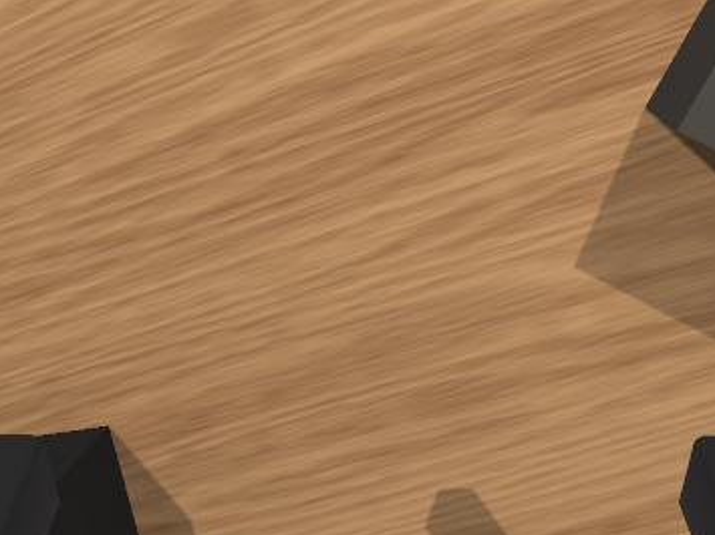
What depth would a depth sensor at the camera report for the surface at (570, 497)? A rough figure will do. The distance from the camera to the surface at (570, 497) is 0.21 m.
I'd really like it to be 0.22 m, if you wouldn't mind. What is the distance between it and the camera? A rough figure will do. The surface at (570, 497) is at a depth of 0.21 m.
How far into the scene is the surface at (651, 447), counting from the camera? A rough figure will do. The camera depth at the surface at (651, 447) is 0.2 m.
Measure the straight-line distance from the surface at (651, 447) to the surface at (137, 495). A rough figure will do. The segment joining the surface at (651, 447) and the surface at (137, 495) has a length of 0.12 m.
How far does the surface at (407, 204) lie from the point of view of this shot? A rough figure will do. Along the camera's viewing axis, the surface at (407, 204) is 0.19 m out.
